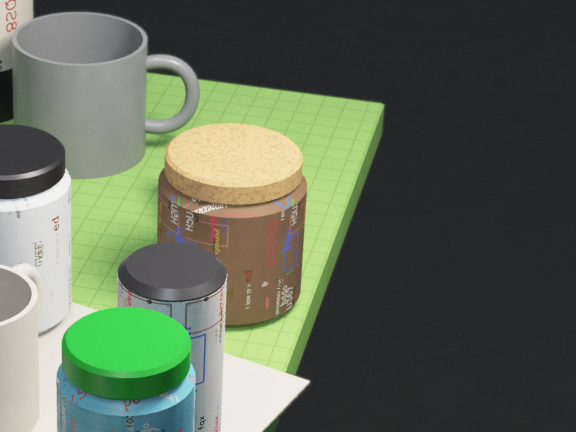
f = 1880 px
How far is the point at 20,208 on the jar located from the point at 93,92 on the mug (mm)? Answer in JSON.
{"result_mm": 215}

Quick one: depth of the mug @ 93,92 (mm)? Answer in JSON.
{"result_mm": 1247}

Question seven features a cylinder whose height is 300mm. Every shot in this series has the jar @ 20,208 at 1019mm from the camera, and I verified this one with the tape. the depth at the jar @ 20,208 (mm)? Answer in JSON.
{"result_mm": 1019}

